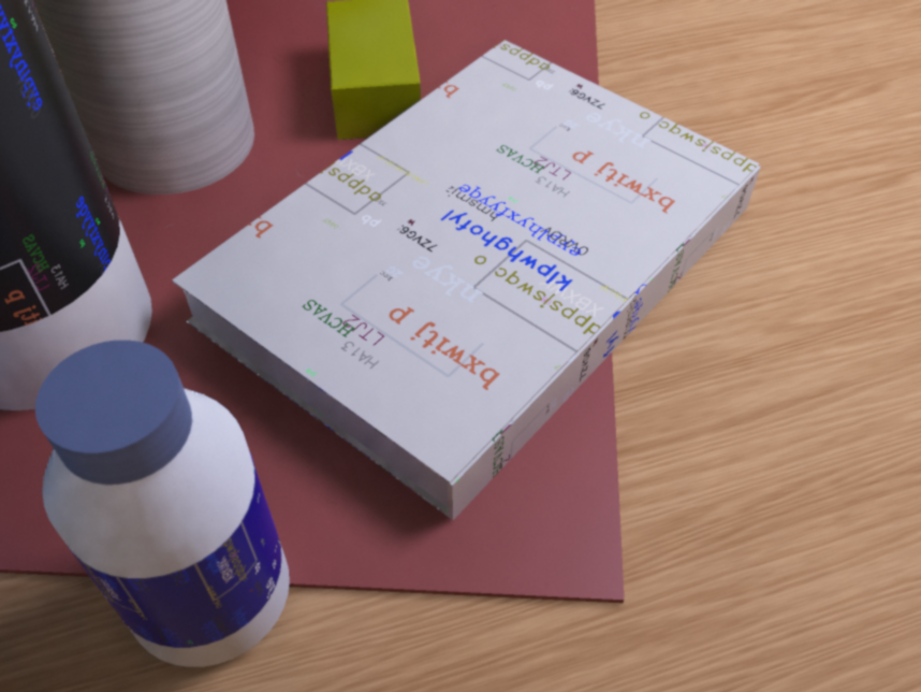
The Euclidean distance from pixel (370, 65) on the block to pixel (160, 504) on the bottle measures 24.5 centimeters.
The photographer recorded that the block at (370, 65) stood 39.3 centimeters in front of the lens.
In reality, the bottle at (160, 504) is 4.7 centimeters wide.
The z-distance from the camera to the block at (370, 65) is 39.3 centimeters.
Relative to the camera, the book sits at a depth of 33.1 centimeters.
